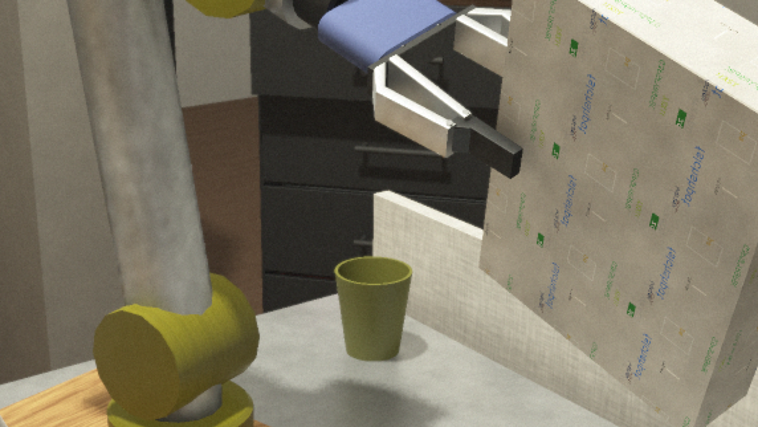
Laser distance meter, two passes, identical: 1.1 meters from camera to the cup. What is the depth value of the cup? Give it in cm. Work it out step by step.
Distance from the camera ≈ 110.0 cm (given)
Answer: 110.0 cm
